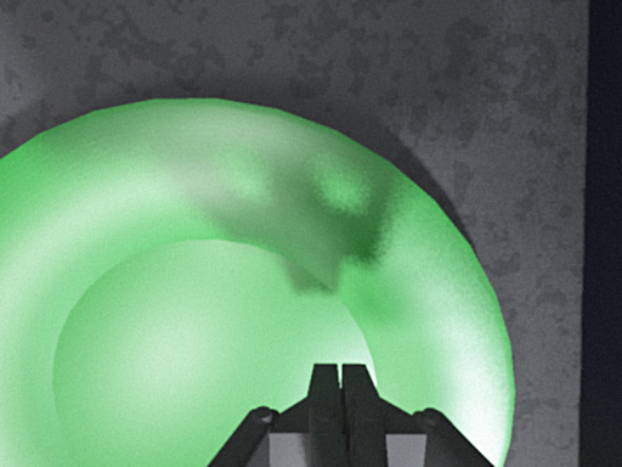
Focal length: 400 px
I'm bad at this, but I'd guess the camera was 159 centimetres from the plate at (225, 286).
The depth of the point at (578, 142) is 14 centimetres.
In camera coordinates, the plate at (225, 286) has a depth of 15 centimetres.
